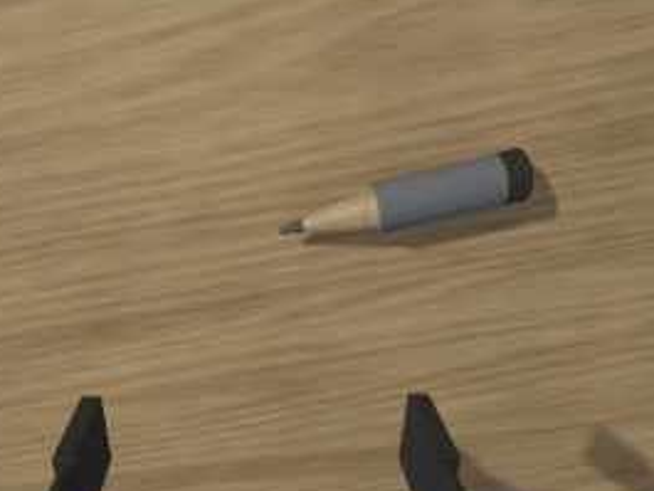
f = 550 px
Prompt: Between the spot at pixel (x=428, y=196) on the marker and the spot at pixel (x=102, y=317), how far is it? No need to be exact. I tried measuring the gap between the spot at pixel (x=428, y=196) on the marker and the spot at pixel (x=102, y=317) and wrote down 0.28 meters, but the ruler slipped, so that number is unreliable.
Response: 0.14 meters.

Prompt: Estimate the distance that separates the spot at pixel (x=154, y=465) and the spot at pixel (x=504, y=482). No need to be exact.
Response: 0.18 meters.

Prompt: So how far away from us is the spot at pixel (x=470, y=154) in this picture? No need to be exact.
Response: 0.22 meters.

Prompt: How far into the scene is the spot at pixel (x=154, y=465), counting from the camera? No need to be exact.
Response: 0.25 meters.

